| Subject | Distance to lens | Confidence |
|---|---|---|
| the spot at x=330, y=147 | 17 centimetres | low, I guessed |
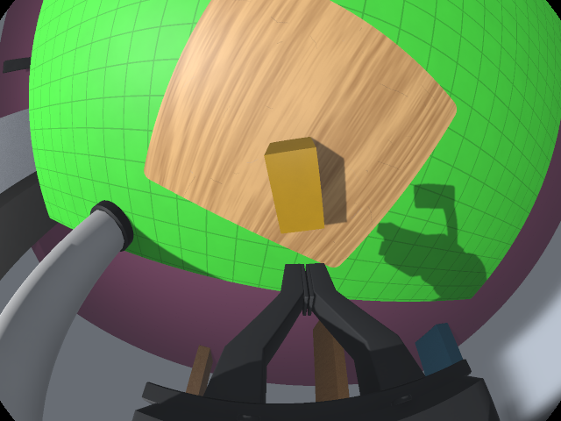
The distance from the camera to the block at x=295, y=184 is 17.4 centimetres.
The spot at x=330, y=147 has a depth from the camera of 20.7 centimetres.
